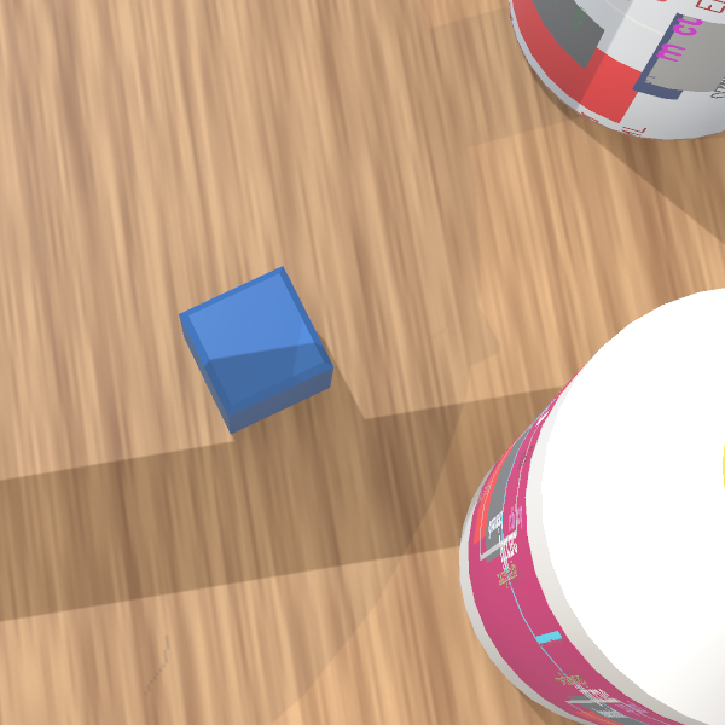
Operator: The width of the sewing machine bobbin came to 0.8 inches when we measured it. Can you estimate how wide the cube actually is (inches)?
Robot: 0.9 inches
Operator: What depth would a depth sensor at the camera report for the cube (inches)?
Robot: 11.7 inches
